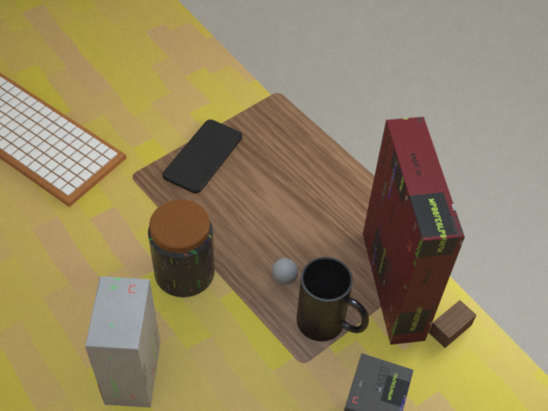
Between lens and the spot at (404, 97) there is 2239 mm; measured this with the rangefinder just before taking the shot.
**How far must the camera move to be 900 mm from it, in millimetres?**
1339 mm

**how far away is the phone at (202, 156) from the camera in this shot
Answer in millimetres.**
1312 mm

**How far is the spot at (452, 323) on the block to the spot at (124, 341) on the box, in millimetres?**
455 mm

